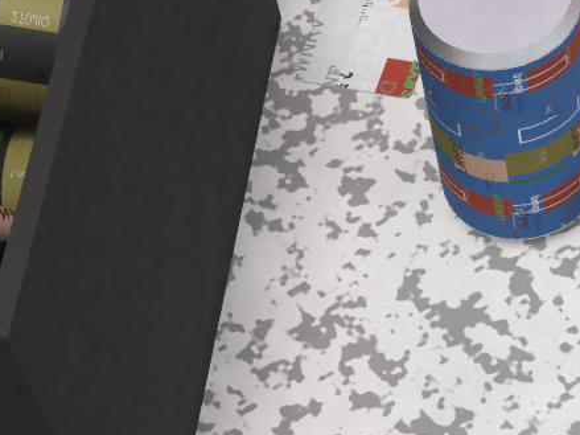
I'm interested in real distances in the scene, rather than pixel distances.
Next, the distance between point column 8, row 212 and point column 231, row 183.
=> Roughly 9.2 centimetres
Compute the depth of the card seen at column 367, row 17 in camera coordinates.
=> Roughly 111.2 centimetres
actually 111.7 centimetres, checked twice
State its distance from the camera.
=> 111.7 centimetres
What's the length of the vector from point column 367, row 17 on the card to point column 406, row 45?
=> Roughly 2.4 centimetres
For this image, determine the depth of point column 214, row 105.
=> Roughly 101.8 centimetres
